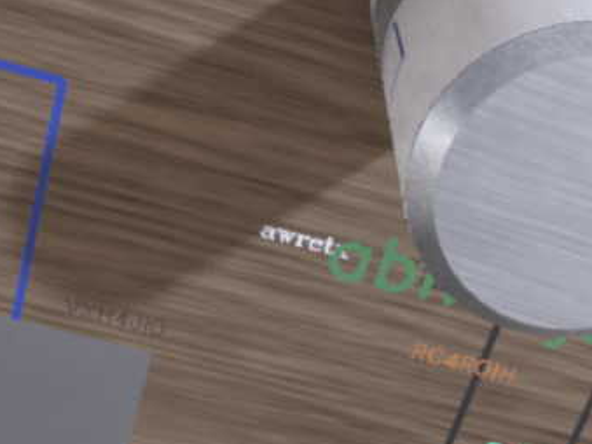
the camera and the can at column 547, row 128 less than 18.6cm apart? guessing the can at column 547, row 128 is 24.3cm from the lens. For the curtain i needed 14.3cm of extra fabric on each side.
Yes.
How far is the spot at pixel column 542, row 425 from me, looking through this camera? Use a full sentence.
Relative to the camera, the spot at pixel column 542, row 425 sits at a depth of 33cm.
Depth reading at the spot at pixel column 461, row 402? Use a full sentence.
The spot at pixel column 461, row 402 has a depth from the camera of 32.6cm.
